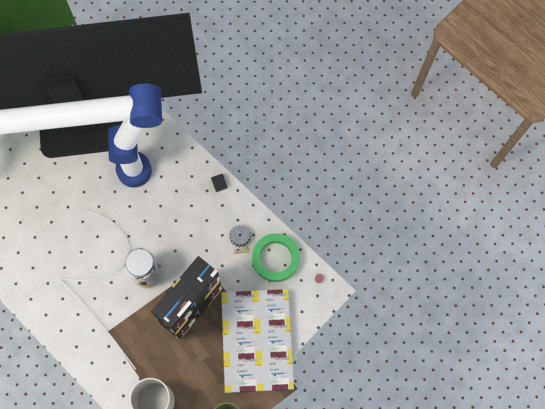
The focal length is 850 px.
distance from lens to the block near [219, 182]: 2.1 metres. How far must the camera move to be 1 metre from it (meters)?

1.1 metres

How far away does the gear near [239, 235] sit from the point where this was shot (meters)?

2.08 metres

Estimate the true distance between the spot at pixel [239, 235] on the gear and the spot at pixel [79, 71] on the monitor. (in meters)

0.55 metres

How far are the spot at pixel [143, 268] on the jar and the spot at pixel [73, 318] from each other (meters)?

0.25 metres

